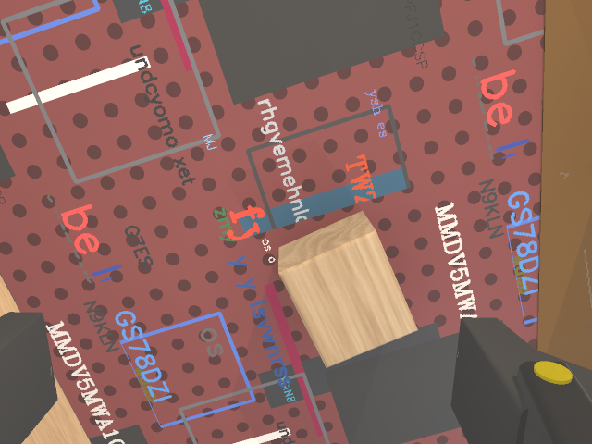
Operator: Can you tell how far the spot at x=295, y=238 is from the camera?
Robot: Depth: 19.3 cm.
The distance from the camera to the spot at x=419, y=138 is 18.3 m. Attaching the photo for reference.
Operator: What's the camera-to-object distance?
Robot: Roughly 18.3 cm. The 18.3 m figure must have the wrong number or unit.
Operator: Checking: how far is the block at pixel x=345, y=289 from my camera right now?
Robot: Its depth is about 16.7 cm.
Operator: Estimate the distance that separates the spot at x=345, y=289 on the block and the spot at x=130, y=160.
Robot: Roughly 10 cm in a straight line.
